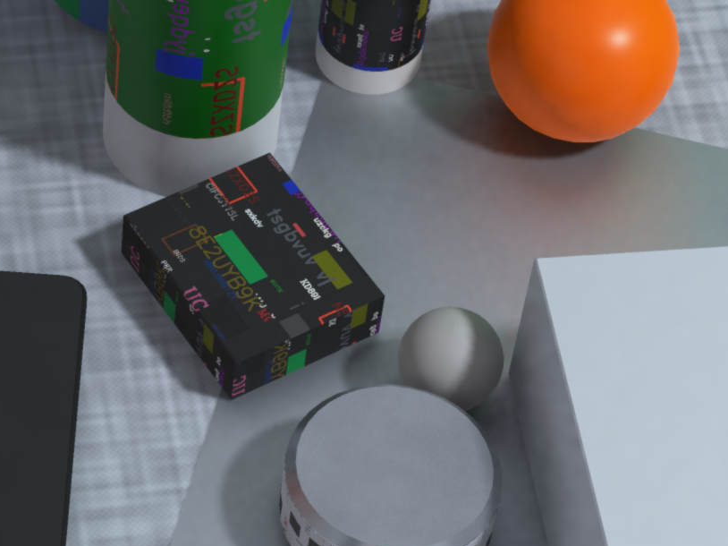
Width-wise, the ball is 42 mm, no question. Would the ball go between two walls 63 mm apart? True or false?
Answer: True.
